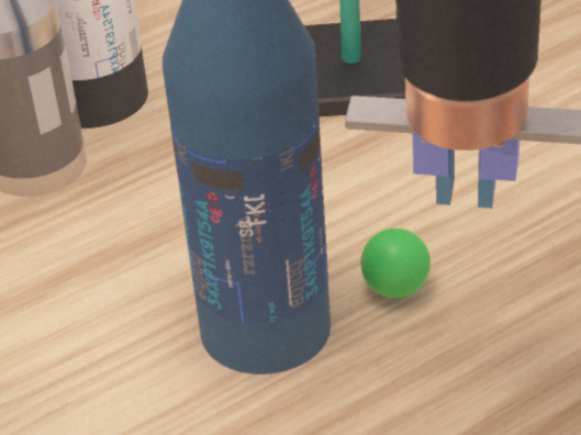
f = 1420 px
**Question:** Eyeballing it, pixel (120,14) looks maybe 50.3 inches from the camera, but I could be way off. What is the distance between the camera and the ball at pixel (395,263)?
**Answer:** 31.8 inches or so.

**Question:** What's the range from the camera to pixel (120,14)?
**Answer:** About 37.5 inches from the camera.

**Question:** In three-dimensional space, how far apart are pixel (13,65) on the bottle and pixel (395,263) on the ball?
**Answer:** Around 10.4 inches.

